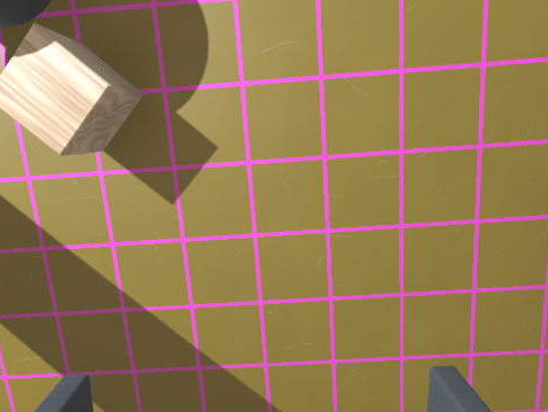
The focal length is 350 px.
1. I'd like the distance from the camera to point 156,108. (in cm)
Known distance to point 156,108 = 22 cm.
22 cm
